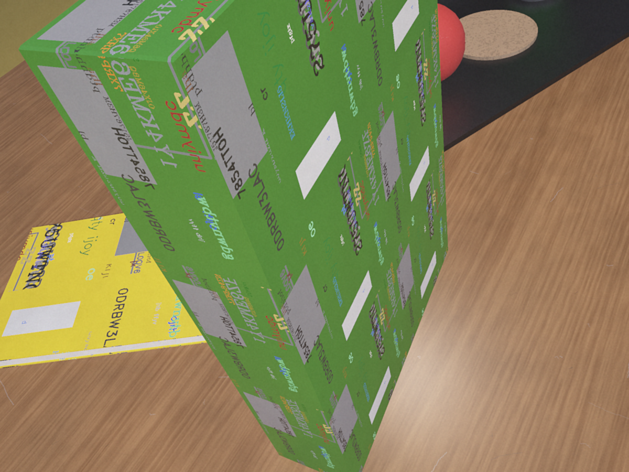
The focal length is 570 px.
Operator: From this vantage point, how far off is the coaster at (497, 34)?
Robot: roughly 0.619m
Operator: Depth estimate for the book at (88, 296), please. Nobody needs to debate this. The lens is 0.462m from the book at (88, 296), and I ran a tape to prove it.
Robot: 0.462m
